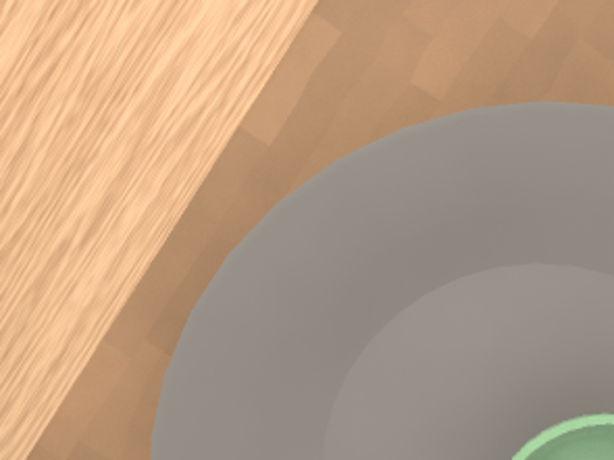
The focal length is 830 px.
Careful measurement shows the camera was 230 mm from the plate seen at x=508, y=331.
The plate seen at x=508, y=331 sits 230 mm from the camera.
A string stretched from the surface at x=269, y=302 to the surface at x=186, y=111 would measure 567 mm.
